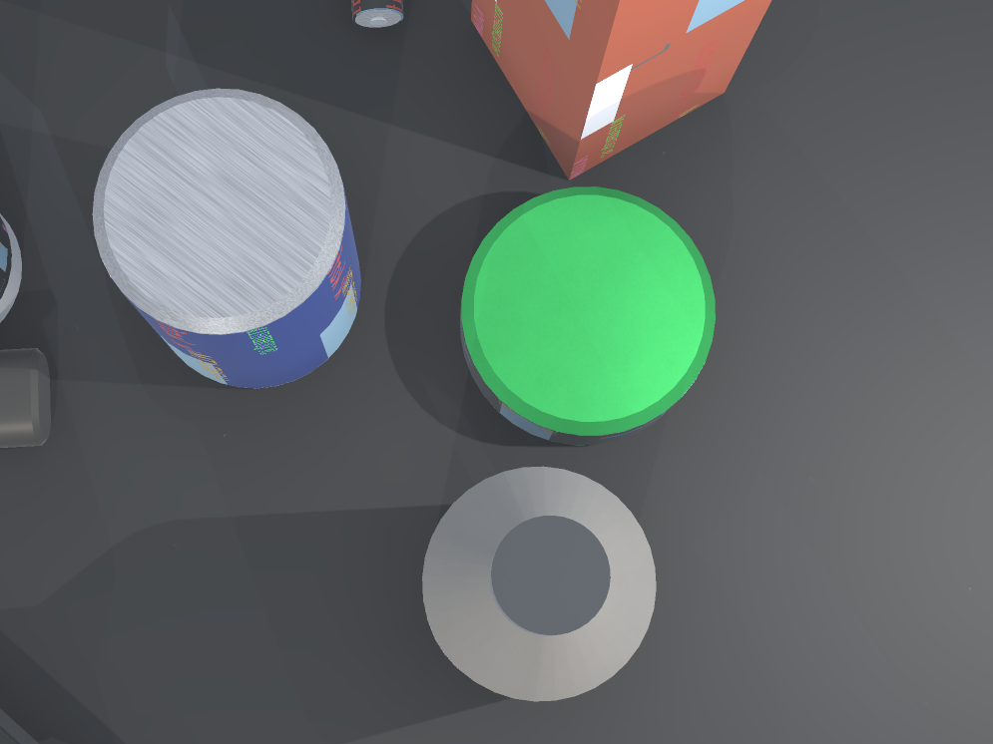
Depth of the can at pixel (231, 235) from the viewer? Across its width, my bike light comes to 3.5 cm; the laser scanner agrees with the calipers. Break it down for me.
Physical size ≈ 7.2 cm
Edge pixels: (144, 316), (331, 152)
Size in pixels = √((331 − 144)² + (316 − 152)²) = 249 px
Focal length ≈ 1690 px
Distance = focal length × physical size / size in pixels = 1690 × 7.2 / 249 = 48.9 cm
